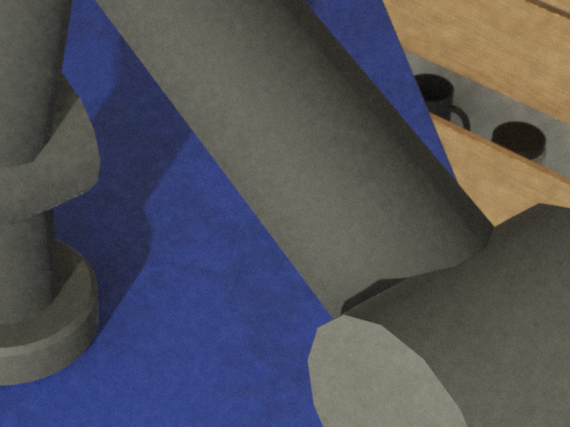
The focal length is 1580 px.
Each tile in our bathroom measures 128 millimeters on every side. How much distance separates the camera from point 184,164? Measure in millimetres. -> 1232
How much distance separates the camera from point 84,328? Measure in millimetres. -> 1057
